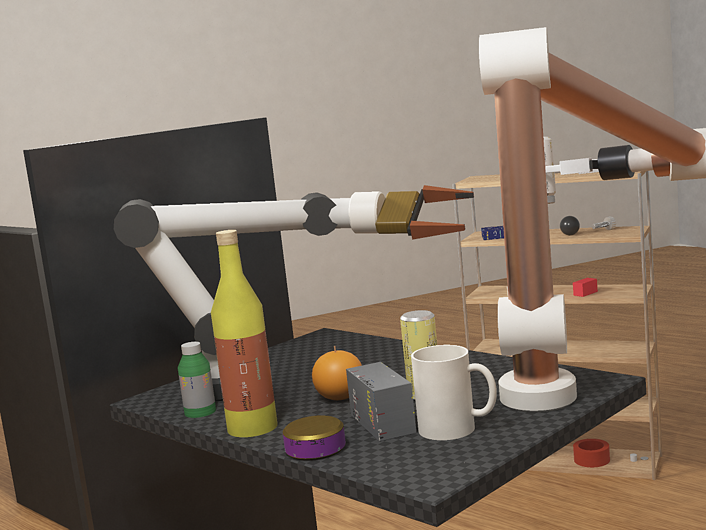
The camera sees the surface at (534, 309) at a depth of 1.35 metres.
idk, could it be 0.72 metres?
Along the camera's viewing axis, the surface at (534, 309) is 1.35 metres out.
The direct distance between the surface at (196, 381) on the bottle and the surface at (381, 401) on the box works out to 0.34 metres.
